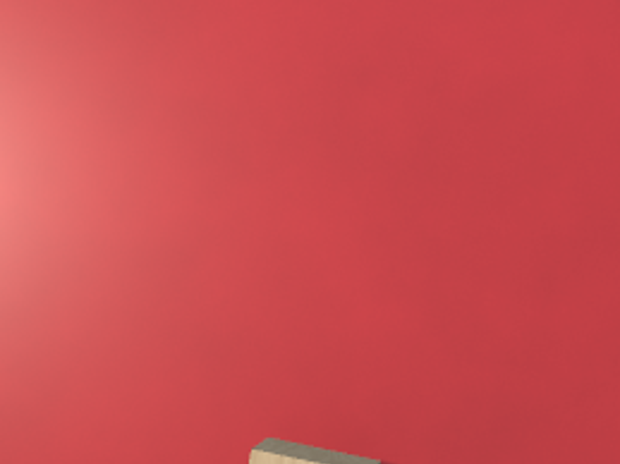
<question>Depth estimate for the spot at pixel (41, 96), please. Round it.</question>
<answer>Approx. 0.33m.</answer>
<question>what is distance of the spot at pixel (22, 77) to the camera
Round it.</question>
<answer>Approx. 0.33m.</answer>
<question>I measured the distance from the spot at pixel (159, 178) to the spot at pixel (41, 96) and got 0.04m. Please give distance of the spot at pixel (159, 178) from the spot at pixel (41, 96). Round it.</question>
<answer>0.04m.</answer>
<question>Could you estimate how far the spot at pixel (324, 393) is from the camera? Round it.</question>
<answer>Approx. 0.3m.</answer>
